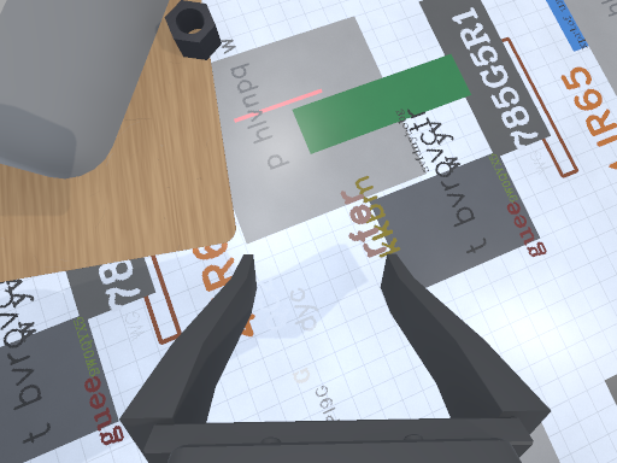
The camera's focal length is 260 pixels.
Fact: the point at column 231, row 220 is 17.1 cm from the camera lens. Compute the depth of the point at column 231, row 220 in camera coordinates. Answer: 17.1 cm.
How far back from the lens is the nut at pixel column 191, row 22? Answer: 18 cm.
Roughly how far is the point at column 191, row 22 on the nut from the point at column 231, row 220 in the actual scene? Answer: 14.1 cm.
